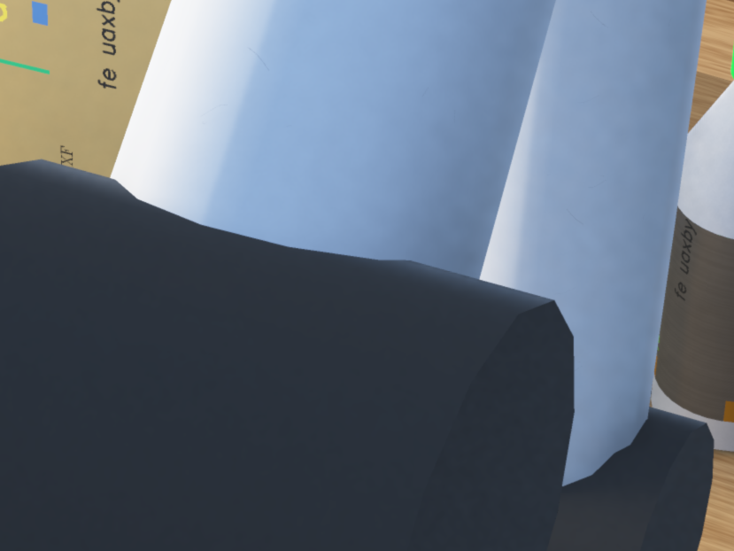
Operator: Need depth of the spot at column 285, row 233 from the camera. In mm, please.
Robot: 506 millimeters
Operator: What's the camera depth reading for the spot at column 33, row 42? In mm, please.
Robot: 1196 millimeters
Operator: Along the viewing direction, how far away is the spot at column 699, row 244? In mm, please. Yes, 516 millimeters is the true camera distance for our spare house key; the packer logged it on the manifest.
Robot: 1203 millimeters
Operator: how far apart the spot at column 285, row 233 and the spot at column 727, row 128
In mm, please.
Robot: 697 millimeters
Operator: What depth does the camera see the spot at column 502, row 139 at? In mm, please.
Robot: 545 millimeters
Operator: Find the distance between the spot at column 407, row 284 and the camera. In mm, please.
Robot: 495 millimeters
